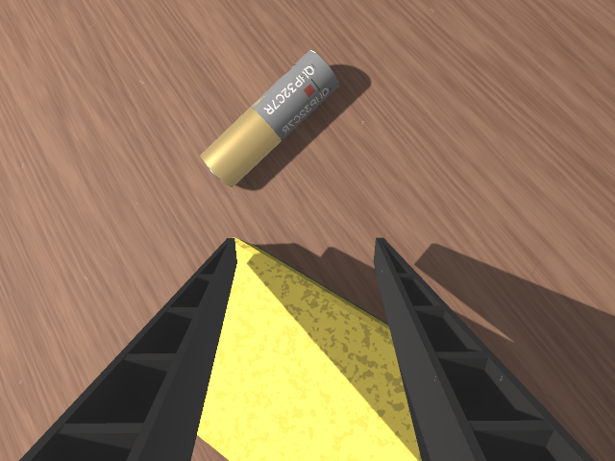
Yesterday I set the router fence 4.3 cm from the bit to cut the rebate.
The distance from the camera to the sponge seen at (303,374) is 14 cm.
